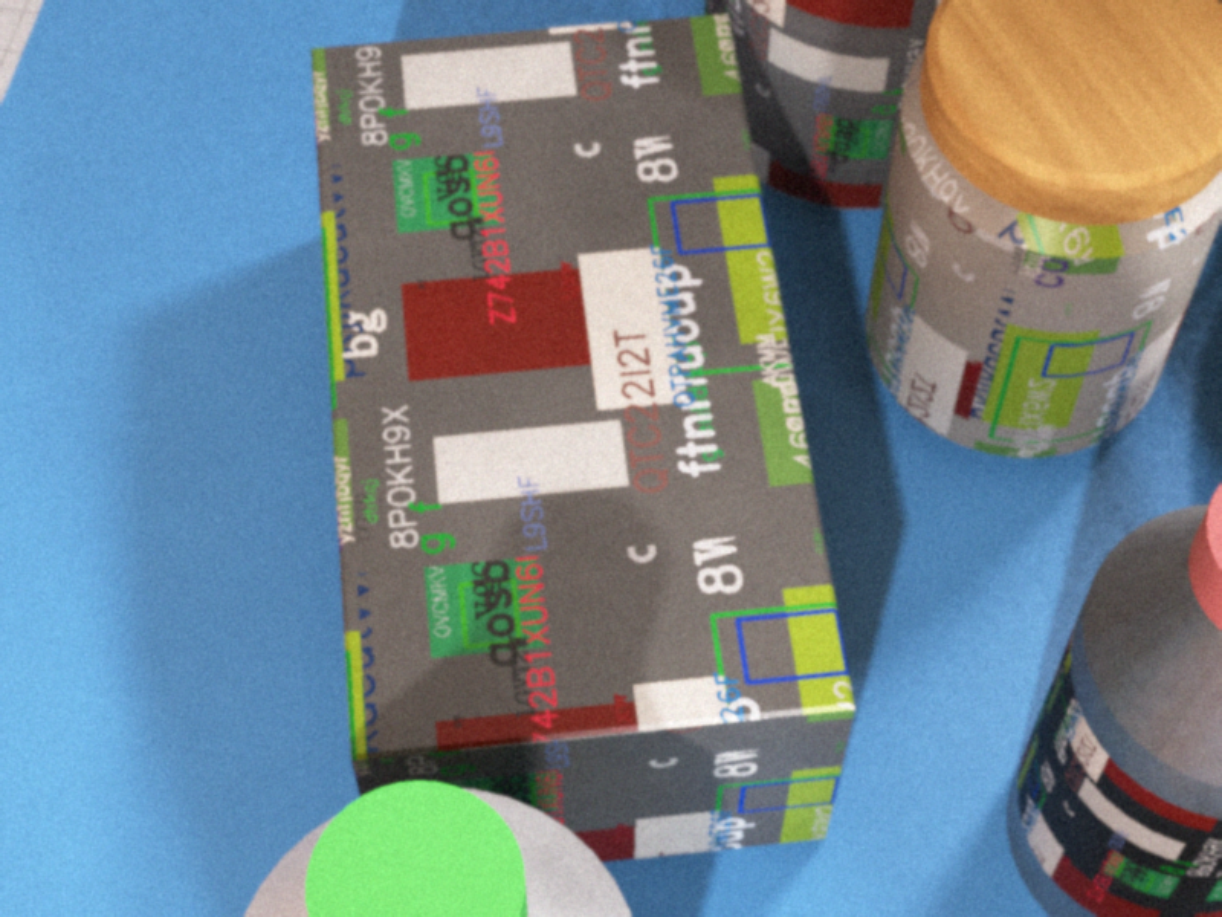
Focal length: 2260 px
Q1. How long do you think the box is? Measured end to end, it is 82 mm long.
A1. 82 mm.

